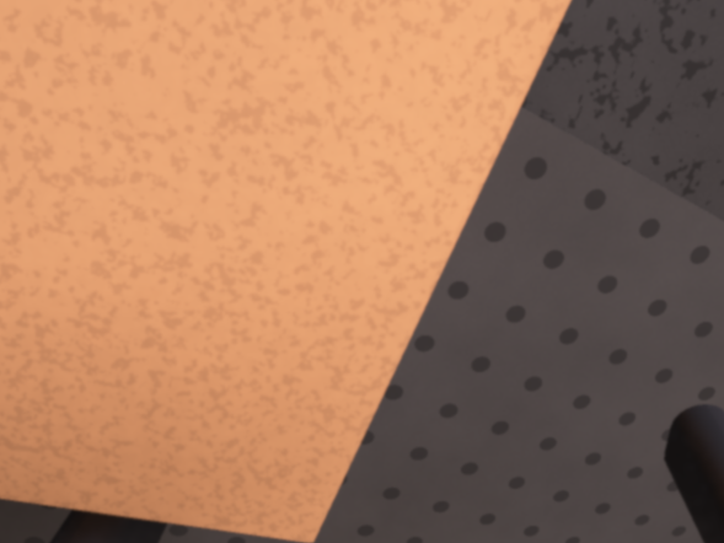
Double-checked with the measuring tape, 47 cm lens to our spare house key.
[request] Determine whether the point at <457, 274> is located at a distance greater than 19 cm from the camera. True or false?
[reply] false
